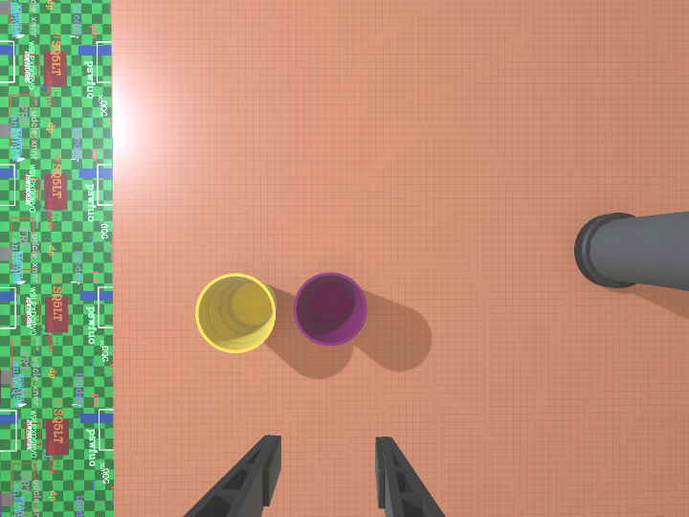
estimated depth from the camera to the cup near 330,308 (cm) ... 53
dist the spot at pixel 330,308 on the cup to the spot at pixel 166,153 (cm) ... 27
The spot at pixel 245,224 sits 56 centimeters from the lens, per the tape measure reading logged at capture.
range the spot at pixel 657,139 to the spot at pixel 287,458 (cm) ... 63
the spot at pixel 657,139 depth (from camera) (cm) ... 57
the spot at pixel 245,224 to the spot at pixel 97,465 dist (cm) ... 111
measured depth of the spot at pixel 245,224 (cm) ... 56
